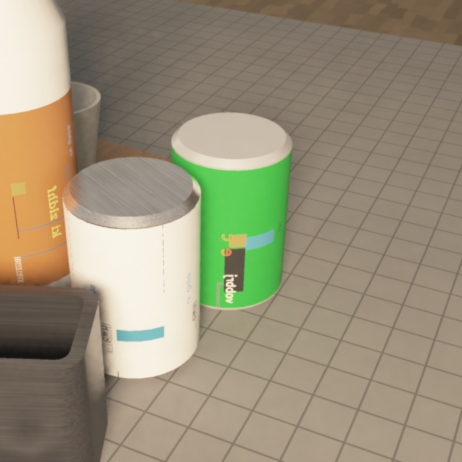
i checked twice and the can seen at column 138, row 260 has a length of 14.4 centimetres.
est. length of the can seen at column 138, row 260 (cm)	14.4
